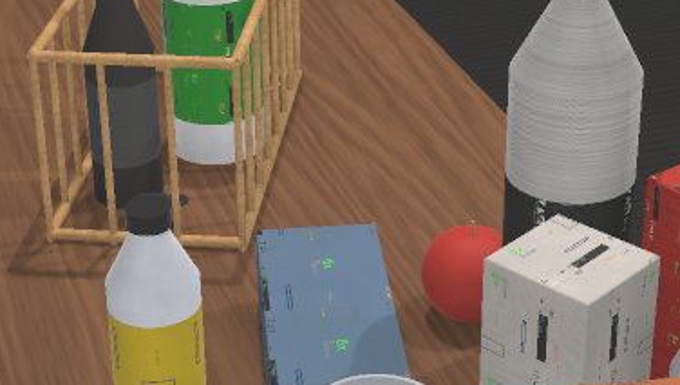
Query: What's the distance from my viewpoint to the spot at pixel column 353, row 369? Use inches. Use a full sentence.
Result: The spot at pixel column 353, row 369 is at a depth of 42.2 inches.
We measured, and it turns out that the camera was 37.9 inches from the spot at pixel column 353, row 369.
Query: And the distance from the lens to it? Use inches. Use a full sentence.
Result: In camera coordinates, the spot at pixel column 353, row 369 has a depth of 37.9 inches.
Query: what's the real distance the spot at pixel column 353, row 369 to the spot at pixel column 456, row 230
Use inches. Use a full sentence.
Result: Between the spot at pixel column 353, row 369 and the spot at pixel column 456, row 230, the distance is 6.7 inches.
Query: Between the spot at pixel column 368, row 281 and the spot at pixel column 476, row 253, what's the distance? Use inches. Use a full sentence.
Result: The straight-line distance between the spot at pixel column 368, row 281 and the spot at pixel column 476, row 253 is 3.1 inches.
